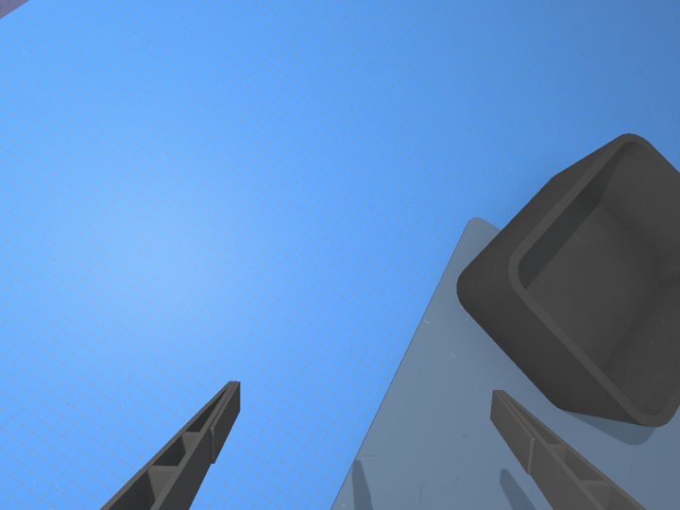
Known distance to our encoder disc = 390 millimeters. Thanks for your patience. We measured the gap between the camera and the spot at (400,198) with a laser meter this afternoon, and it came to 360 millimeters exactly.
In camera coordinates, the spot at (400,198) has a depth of 360 millimeters.
